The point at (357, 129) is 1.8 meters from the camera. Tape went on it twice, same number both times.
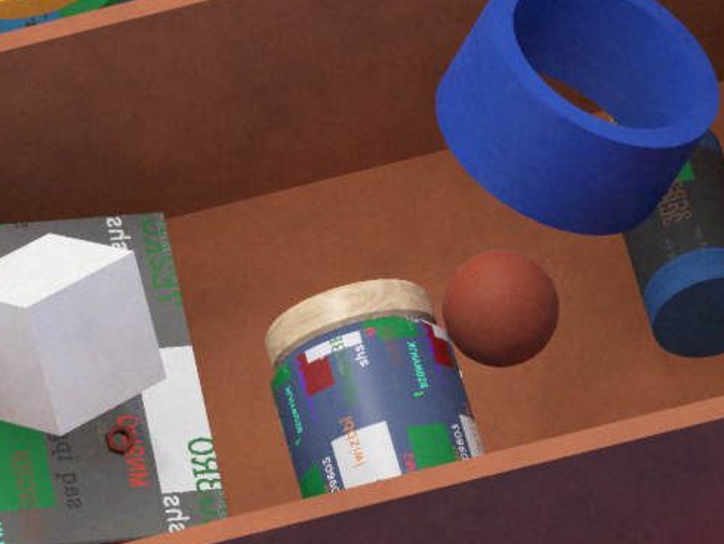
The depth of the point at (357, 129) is 1.8 meters.
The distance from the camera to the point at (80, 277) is 1.64 meters.
